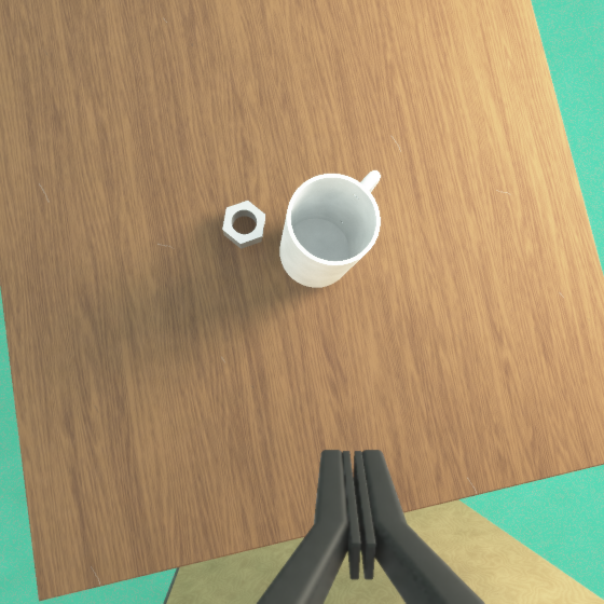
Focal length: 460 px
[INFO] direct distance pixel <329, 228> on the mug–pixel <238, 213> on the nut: 9 centimeters
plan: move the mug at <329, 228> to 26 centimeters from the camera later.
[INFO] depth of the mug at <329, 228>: 47 centimeters
